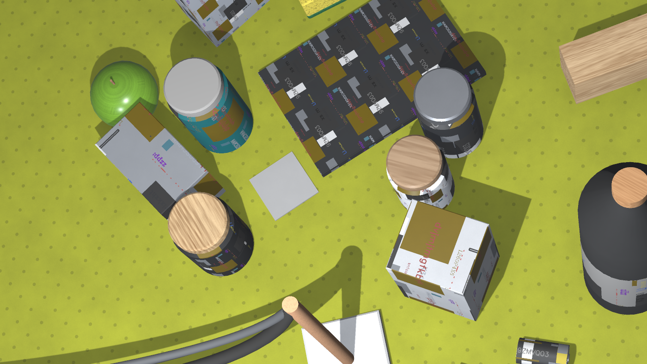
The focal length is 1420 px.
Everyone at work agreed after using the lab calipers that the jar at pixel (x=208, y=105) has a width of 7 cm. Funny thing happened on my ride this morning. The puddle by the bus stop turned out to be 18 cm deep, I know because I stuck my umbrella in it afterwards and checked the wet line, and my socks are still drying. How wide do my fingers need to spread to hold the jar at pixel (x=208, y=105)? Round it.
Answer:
7 cm
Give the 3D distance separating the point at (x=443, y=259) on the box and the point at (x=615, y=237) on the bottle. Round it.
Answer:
around 22 cm
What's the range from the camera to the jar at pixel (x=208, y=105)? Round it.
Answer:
around 156 cm
